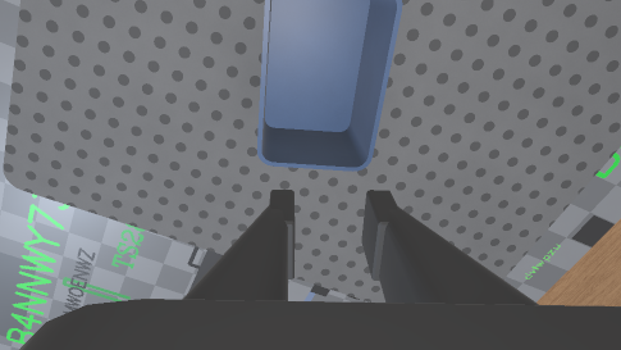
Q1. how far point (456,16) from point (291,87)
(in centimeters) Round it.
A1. approx 11 cm

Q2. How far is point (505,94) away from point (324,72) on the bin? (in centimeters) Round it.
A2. They're about 12 cm apart.

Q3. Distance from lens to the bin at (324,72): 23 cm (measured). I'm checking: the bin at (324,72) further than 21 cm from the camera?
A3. yep

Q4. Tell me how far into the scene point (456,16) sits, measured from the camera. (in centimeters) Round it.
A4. It's 22 cm away.

